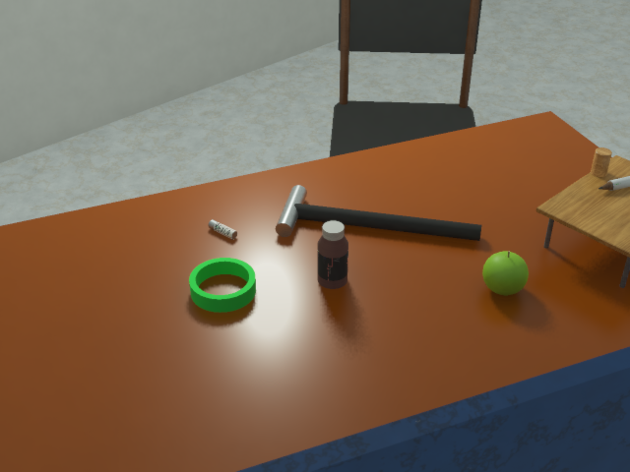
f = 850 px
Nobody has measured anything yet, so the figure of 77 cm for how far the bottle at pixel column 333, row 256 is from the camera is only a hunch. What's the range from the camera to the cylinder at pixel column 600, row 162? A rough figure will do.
130 cm
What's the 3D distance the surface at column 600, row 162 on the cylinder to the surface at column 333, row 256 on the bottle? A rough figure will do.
45 cm
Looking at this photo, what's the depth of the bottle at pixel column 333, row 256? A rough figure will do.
118 cm
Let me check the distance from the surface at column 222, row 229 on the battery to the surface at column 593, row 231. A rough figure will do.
55 cm
